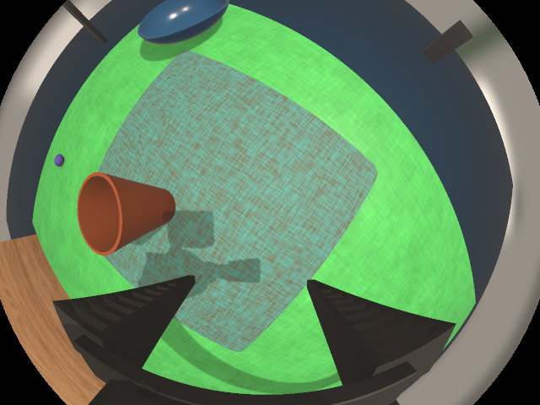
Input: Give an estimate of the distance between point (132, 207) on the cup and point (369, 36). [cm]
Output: 200.7 centimeters
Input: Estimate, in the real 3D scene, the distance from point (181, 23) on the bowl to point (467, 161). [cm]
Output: 253.6 centimeters
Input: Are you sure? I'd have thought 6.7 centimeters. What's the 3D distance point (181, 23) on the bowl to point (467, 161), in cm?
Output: 253.6 centimeters
